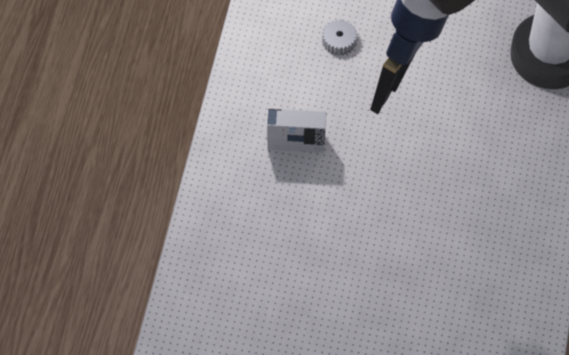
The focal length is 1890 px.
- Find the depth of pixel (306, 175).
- 275cm
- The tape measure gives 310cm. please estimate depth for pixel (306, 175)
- 310cm
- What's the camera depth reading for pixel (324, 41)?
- 320cm
